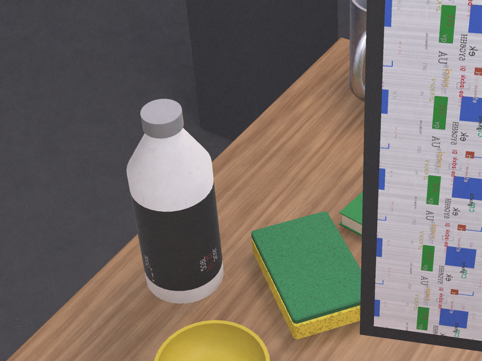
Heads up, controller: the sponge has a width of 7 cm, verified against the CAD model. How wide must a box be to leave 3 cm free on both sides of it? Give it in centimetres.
13 cm
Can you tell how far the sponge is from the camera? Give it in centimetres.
approximately 78.9 cm
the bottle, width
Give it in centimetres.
approximately 6.2 cm
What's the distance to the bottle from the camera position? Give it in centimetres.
approximately 73.9 cm
